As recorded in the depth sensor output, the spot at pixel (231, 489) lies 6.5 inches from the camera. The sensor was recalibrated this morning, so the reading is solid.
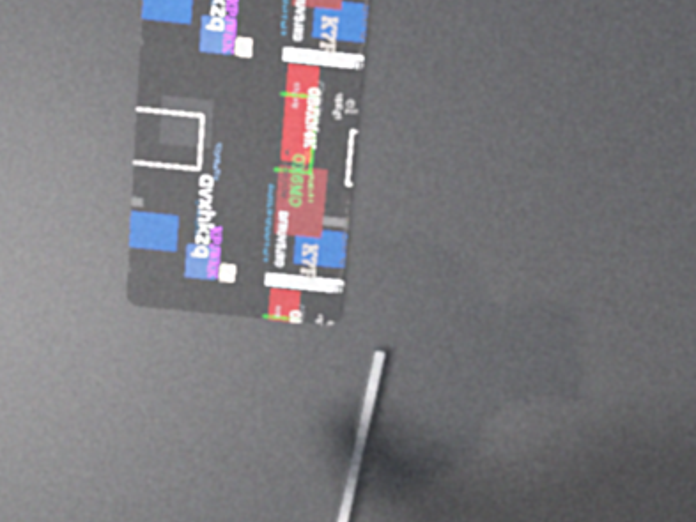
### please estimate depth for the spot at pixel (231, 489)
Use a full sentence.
The range from the camera to the spot at pixel (231, 489) is 6.5 inches.

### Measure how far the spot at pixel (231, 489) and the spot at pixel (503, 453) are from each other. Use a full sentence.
A string stretched from the spot at pixel (231, 489) to the spot at pixel (503, 453) would measure 2.3 inches.

